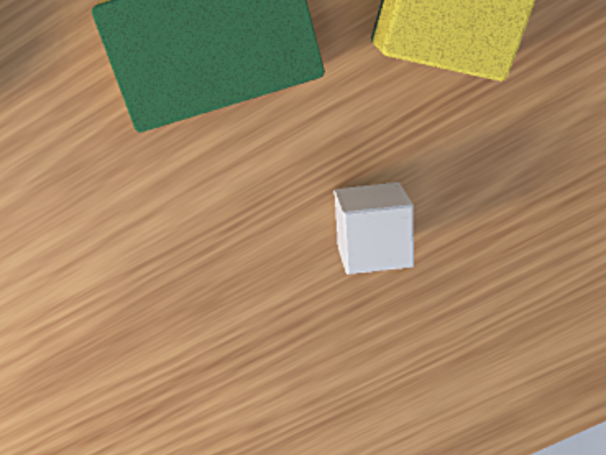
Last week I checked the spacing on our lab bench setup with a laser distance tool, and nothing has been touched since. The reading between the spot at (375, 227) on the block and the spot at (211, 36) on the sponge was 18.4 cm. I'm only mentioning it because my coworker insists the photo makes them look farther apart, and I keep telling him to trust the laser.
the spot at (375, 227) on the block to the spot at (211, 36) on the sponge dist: 18.4 cm
